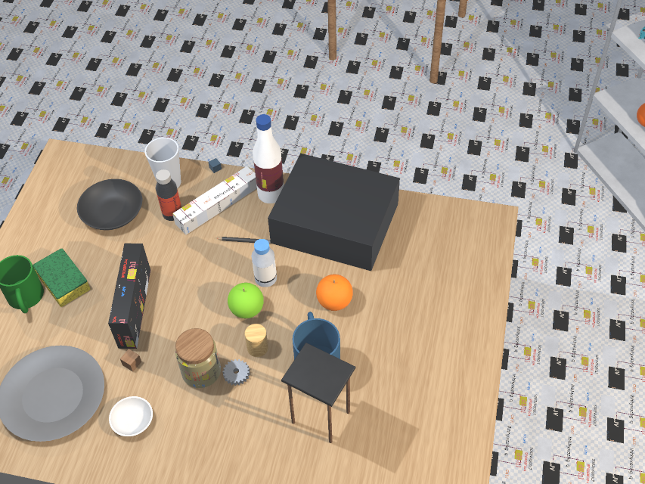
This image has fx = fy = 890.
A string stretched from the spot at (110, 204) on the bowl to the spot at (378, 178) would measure 60 centimetres.
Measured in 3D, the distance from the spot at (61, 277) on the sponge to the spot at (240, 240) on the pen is 38 centimetres.
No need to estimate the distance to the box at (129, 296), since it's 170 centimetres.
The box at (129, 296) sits 170 centimetres from the camera.
